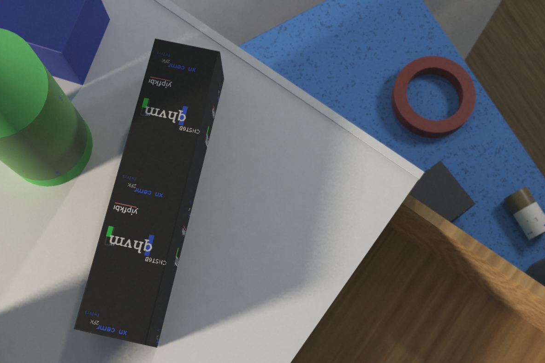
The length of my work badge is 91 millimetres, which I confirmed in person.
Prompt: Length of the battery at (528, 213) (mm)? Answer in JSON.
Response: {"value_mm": 62}

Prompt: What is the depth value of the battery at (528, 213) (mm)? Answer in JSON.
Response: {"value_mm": 927}

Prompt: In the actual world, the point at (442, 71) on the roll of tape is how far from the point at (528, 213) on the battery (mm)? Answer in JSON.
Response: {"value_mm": 221}

